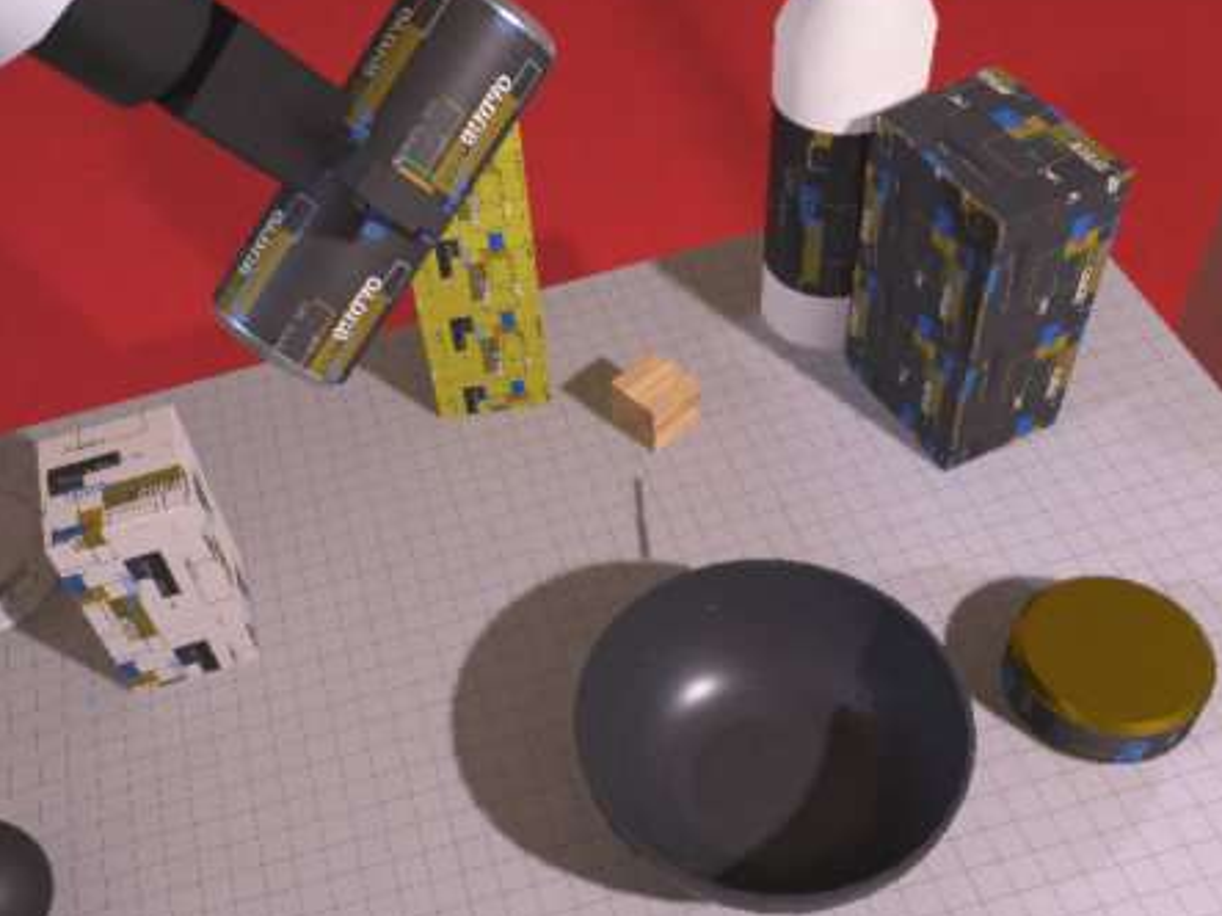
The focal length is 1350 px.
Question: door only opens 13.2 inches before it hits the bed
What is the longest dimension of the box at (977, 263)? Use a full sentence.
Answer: The overall length of the box at (977, 263) works out to 7.2 inches.

